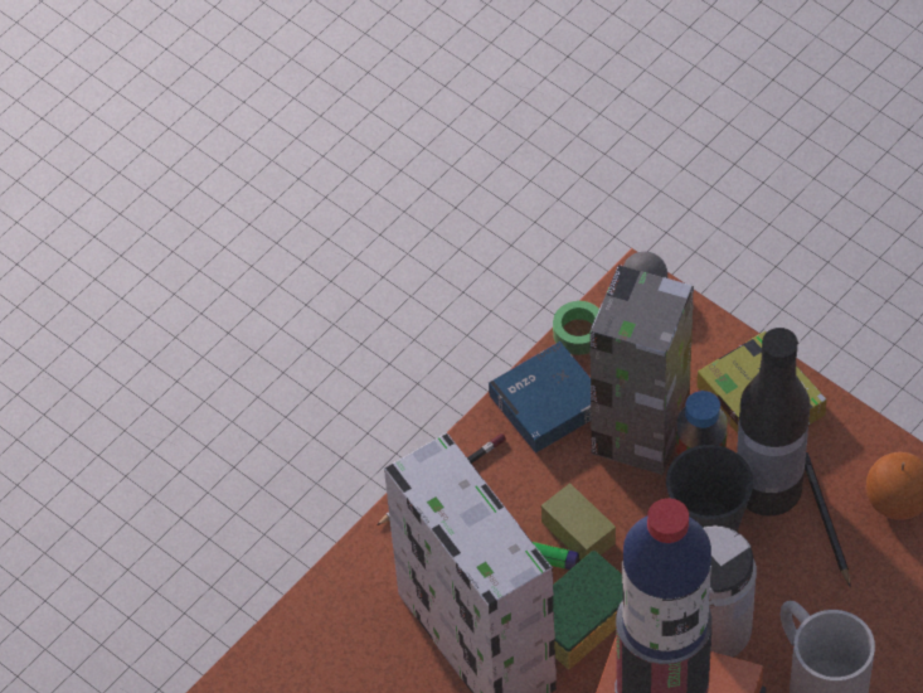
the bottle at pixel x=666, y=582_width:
0.06 meters.
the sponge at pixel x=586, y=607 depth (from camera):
2.77 meters.
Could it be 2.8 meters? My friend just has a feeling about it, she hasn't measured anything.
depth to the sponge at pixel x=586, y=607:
2.77 meters.
